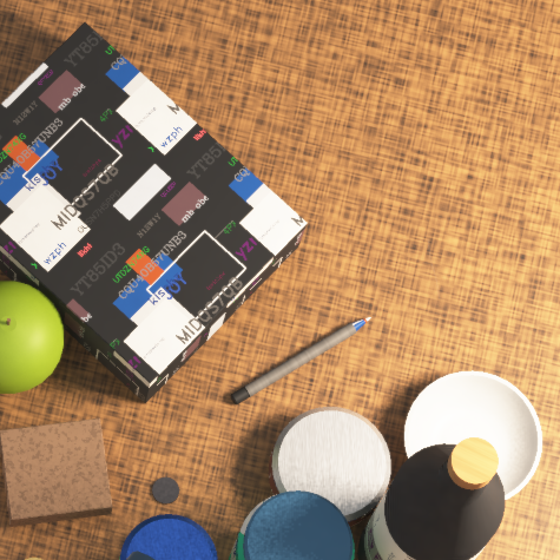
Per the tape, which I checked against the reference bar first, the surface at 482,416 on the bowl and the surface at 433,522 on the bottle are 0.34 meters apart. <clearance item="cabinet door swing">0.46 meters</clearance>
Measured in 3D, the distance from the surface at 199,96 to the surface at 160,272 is 0.23 meters.
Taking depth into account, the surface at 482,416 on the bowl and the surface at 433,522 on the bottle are 0.34 meters apart.
